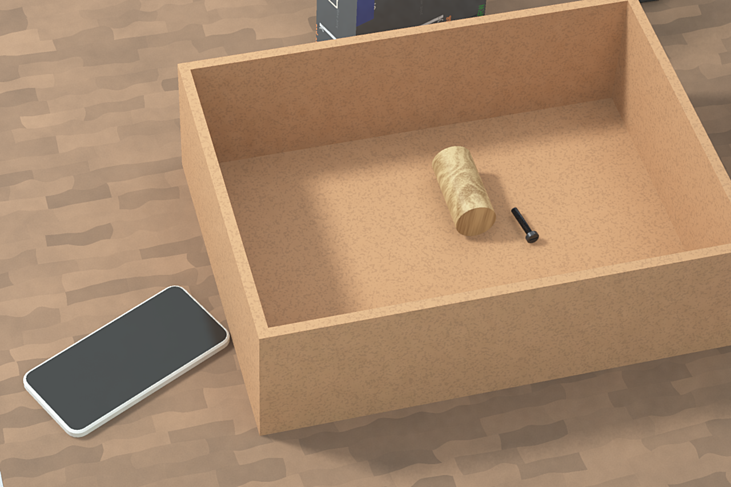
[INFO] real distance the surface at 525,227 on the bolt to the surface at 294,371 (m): 0.29
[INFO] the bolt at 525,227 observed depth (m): 1.81
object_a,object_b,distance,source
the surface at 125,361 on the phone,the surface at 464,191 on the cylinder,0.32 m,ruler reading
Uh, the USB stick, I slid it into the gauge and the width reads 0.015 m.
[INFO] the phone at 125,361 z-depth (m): 1.7
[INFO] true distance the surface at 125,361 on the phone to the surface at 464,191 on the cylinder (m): 0.32
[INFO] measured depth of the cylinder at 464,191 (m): 1.8
